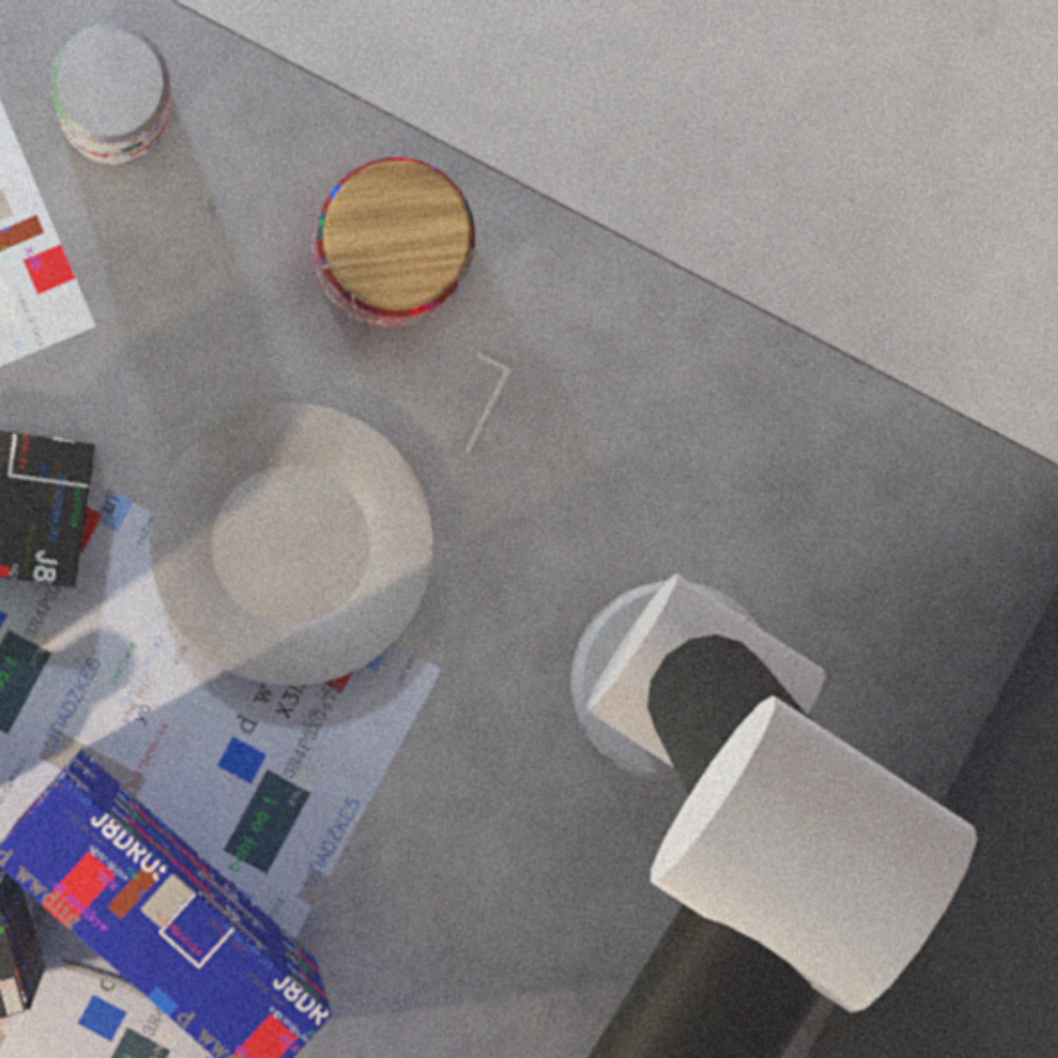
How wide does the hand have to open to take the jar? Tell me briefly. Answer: About 0.09 meters across.
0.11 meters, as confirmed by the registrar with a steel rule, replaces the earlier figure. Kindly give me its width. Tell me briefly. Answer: That's given as 0.11 meters.
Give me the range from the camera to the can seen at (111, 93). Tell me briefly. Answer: The depth is 2.53 meters.
